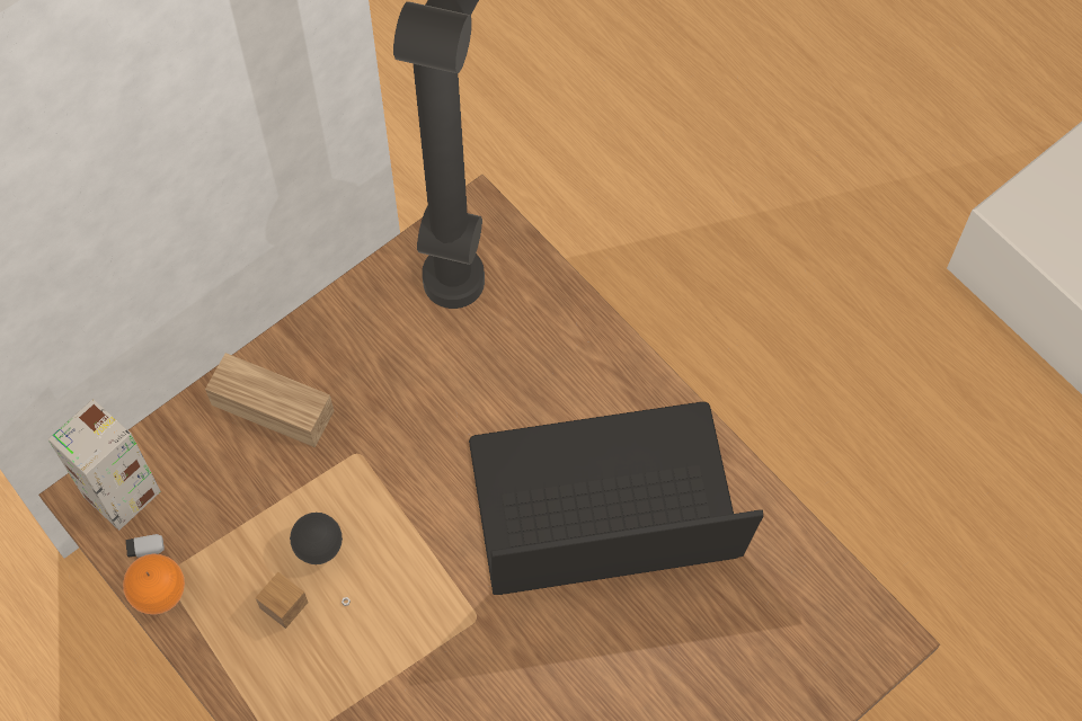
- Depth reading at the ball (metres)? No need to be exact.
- 2.3m
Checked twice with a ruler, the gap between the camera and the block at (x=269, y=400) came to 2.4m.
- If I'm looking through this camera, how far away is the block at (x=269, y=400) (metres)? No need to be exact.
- 2.4m
